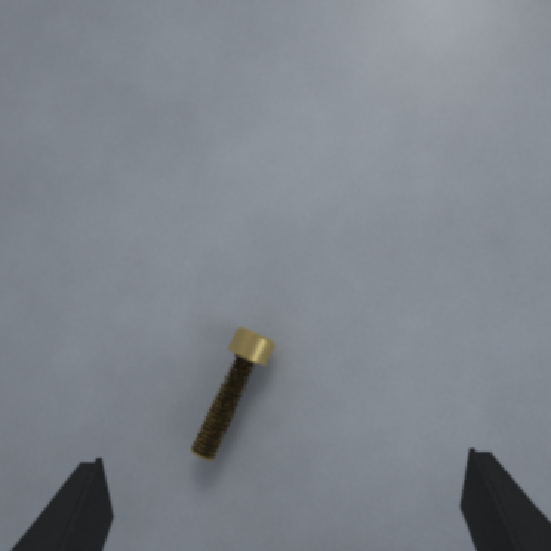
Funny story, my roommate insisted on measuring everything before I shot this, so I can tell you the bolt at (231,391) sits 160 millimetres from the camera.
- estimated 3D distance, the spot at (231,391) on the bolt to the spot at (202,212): 63 millimetres
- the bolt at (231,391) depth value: 160 millimetres
